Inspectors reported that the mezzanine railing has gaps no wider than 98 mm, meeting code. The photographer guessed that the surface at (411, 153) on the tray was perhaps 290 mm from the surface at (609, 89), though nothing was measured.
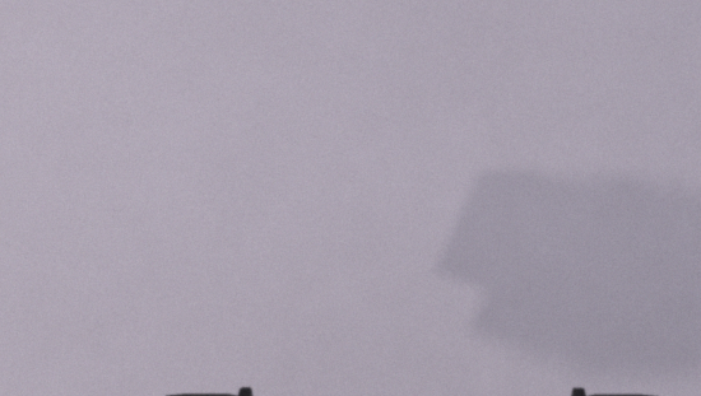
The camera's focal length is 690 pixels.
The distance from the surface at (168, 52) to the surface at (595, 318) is 120 mm.
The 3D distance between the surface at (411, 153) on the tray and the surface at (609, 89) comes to 52 mm.
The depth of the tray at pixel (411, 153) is 166 mm.
